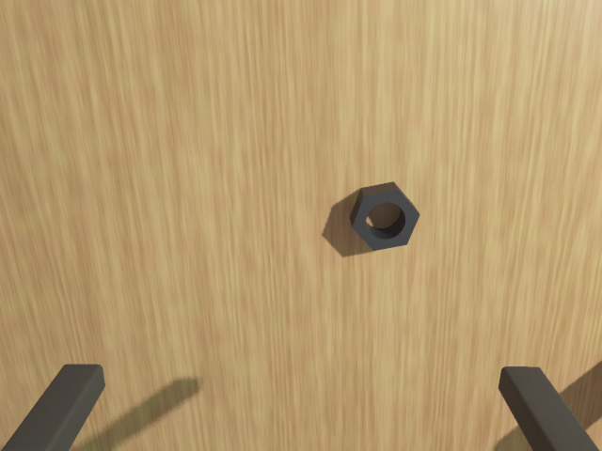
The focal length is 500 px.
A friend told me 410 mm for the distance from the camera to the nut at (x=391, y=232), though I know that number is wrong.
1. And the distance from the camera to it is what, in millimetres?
222 mm
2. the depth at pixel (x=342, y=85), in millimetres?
208 mm
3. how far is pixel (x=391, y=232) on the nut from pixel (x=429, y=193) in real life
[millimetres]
25 mm
